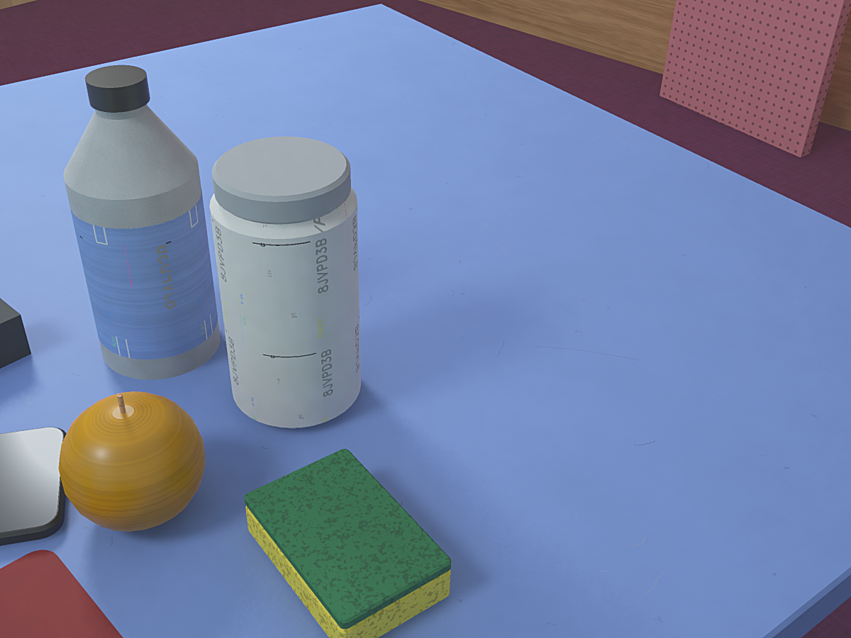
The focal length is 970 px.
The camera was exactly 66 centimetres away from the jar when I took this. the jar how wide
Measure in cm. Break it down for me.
Distance = 66.0 cm (from the question)
Endpoints: (219, 284), (358, 280)
Apparent size = √((358 - 219)² + (284 - 280)²) = 139 px
Actual size = distance · apparent size / focal length = 66.0 · 139 / 970 = 9.5 cm
